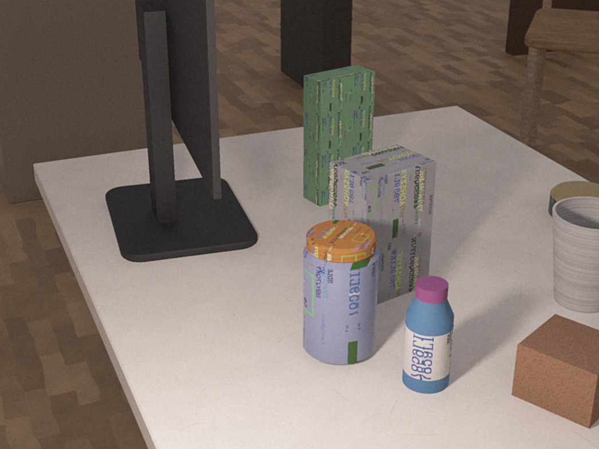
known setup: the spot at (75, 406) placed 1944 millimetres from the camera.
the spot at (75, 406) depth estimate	1944 millimetres
